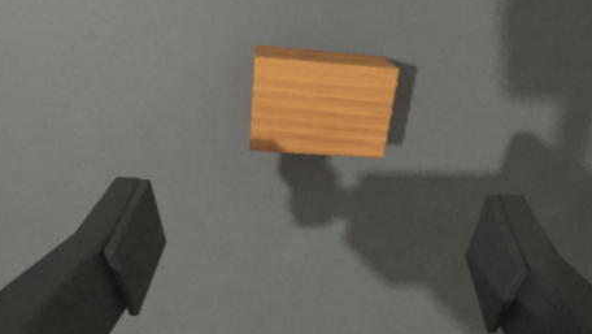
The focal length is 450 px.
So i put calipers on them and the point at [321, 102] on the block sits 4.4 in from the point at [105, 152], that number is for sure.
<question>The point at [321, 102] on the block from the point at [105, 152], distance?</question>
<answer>4.4 in.</answer>
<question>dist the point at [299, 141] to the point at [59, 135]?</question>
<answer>Approx. 4.6 in.</answer>
